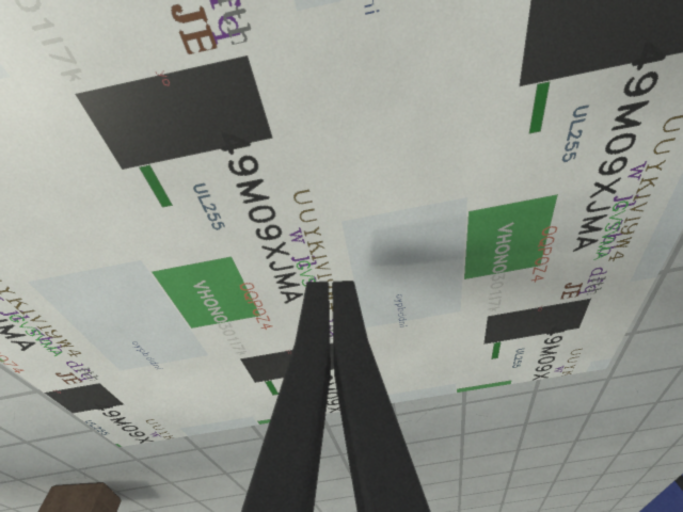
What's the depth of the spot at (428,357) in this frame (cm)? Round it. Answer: It's about 17 centimetres away.
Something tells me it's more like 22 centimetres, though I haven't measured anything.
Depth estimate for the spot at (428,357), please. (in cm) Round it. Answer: 17 centimetres, roughly.
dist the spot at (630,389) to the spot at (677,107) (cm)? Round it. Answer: They're about 19 centimetres apart.
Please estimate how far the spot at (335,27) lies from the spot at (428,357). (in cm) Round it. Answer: They're about 15 centimetres apart.
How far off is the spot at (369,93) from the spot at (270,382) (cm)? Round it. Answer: That's roughly 15 centimetres.
